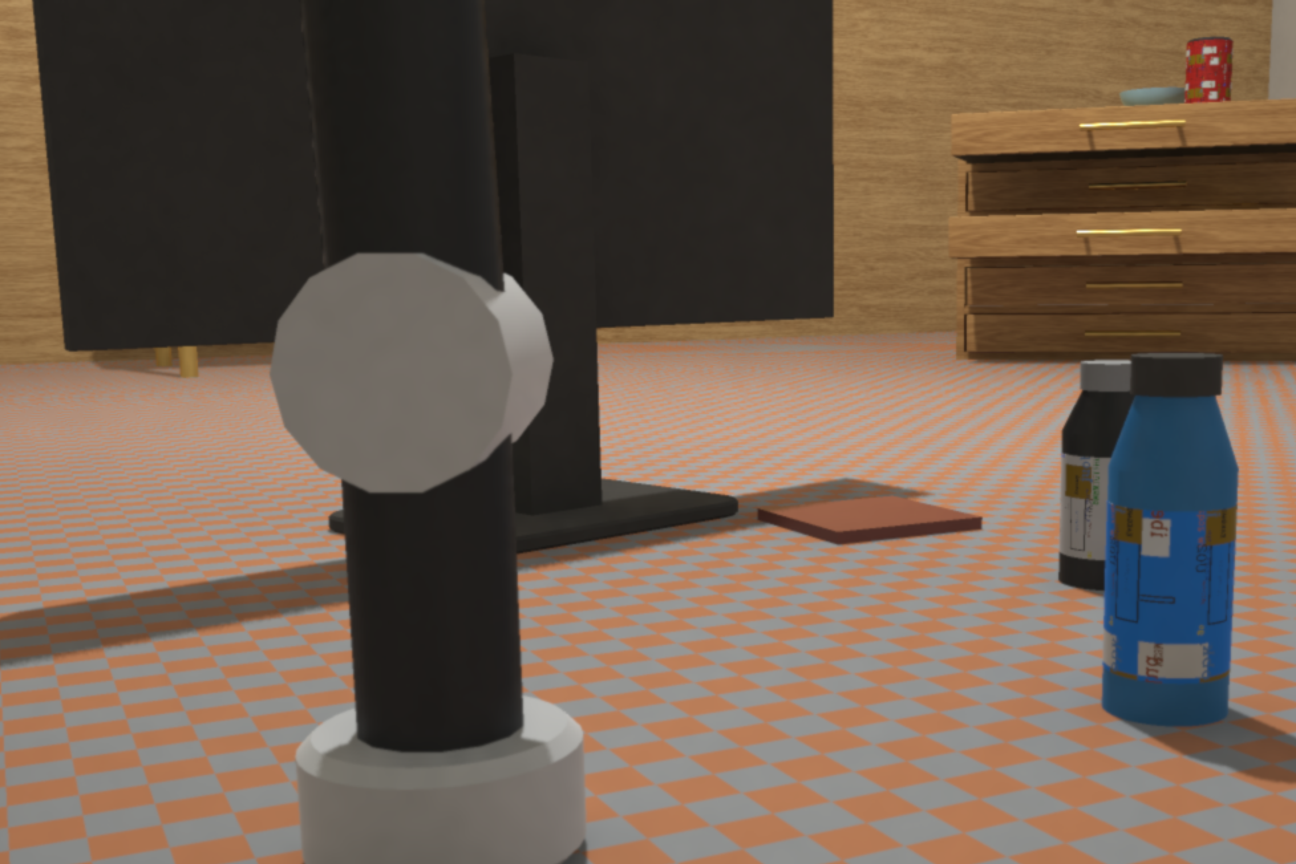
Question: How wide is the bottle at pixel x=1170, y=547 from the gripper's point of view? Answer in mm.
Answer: about 42 millimetres

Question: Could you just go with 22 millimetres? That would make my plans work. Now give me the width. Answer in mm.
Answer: about 42 millimetres

